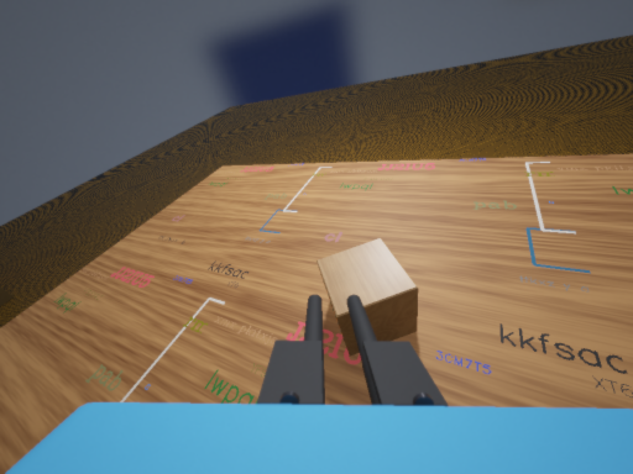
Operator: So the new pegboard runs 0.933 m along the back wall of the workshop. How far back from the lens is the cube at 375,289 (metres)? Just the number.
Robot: 0.184
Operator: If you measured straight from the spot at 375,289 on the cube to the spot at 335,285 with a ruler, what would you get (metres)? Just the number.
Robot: 0.03
